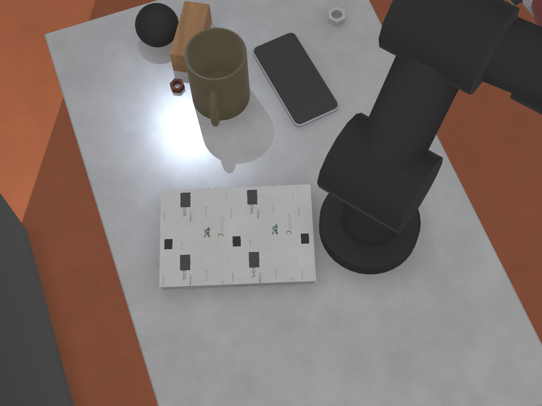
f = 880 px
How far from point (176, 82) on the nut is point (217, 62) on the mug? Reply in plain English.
A straight line from point (217, 62) on the mug to point (176, 82) on the nut would be 7 cm long.

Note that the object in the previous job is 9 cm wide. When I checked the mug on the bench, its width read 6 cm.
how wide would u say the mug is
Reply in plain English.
The true width of the mug is 6 cm.

